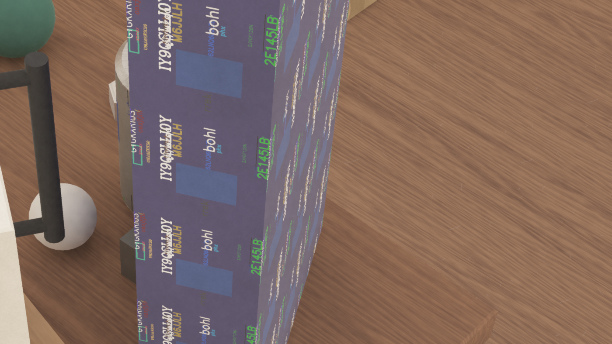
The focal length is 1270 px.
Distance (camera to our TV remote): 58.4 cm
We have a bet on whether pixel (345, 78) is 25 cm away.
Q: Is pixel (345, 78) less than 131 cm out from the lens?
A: no
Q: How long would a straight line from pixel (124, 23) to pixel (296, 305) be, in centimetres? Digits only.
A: 155.4
